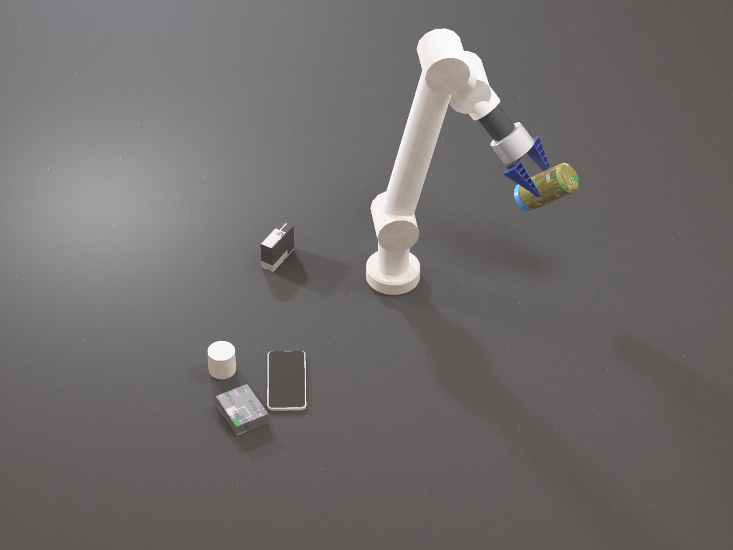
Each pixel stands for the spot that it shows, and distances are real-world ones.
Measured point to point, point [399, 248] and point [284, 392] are 0.38 m apart.
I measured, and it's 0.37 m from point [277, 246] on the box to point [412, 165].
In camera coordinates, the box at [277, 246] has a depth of 3.54 m.
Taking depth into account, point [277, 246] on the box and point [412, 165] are 0.37 m apart.
